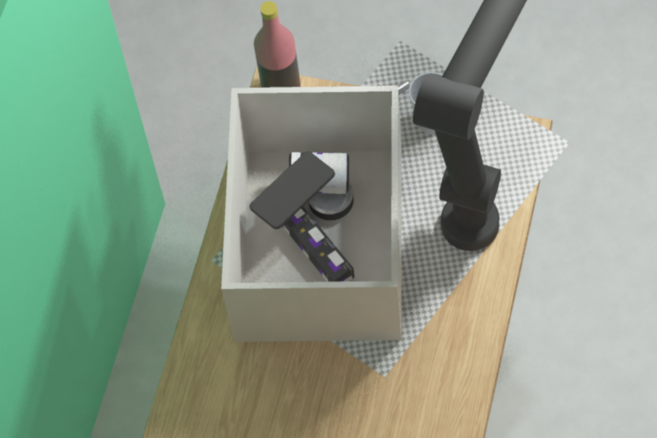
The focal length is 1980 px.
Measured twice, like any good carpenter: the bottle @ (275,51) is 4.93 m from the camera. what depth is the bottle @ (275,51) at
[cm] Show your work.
Depth ~ 493.0 cm (your figure)
So the depth is 493.0 cm.
